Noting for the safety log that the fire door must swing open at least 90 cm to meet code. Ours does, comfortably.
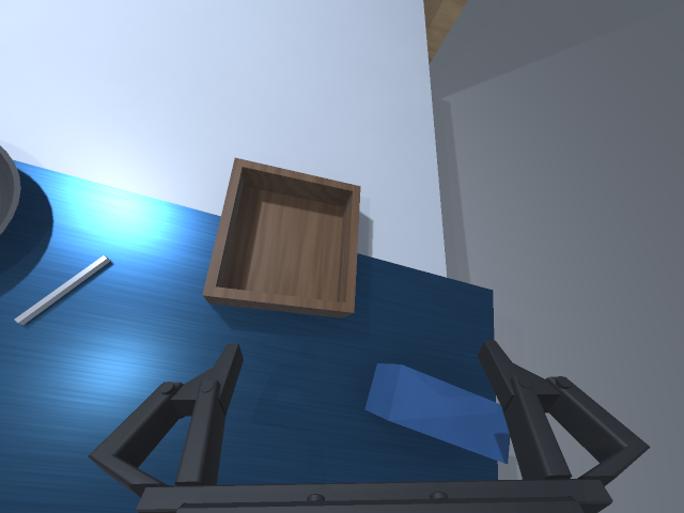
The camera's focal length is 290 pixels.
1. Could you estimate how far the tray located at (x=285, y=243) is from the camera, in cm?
23.8 cm
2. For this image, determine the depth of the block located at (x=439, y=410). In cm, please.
19.2 cm
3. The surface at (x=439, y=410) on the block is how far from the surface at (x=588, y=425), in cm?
10.1 cm
